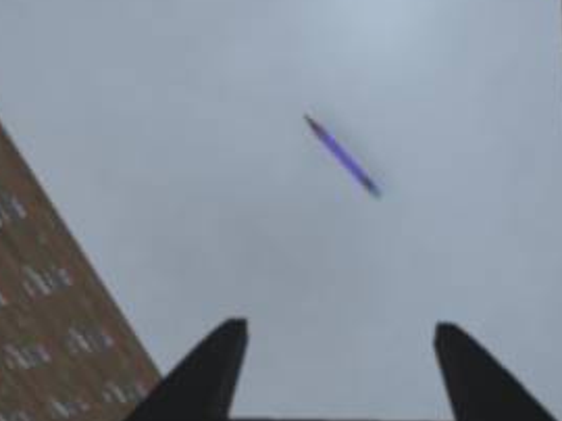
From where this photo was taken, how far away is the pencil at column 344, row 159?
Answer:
That's 39.5cm.
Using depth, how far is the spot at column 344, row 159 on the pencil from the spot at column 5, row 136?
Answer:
Straight line: 148.1cm.
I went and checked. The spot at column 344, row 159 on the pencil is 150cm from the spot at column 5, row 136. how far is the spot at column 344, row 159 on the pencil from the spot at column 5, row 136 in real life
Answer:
It's 150cm.
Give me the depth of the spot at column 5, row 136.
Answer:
151.4cm from the camera.
